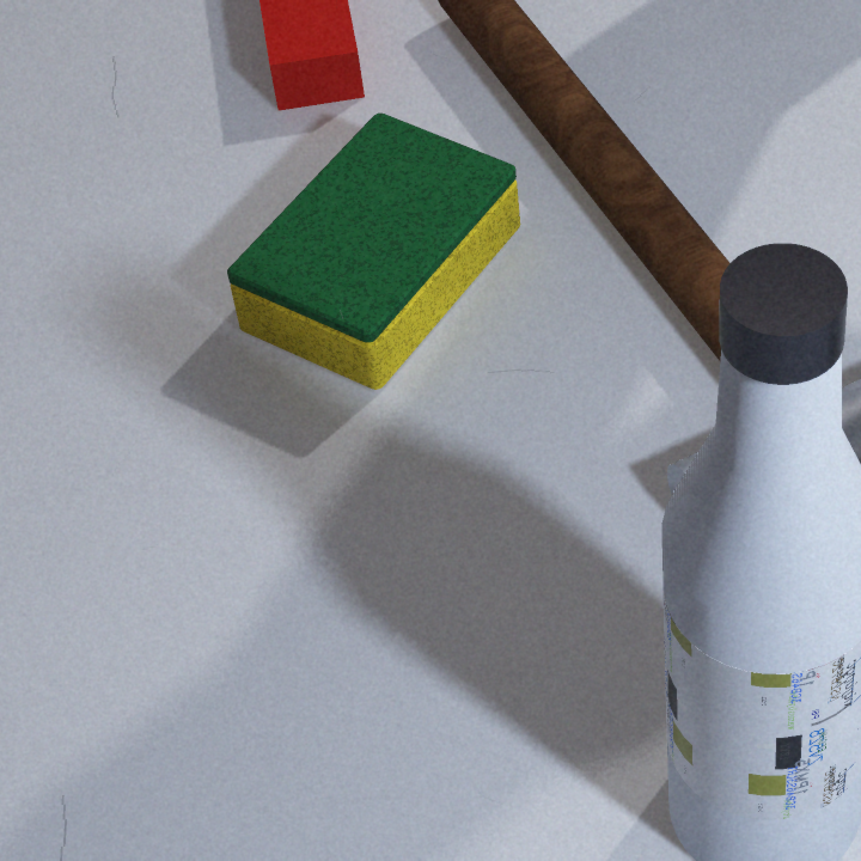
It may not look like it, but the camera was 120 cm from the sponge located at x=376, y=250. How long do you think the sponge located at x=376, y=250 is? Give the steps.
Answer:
Distance from the camera = 120.0 cm (from the question)
Endpoints: (286, 350), (461, 145)
Size in pixels = sqrt((461 - 286)^2 + (350 - 145)^2) = 270 px
Focal length ≈ 2320 px
Physical size = distance from the camera * size in pixels / focal length = 120.0 * 270 / 2320 = 14.0 cm
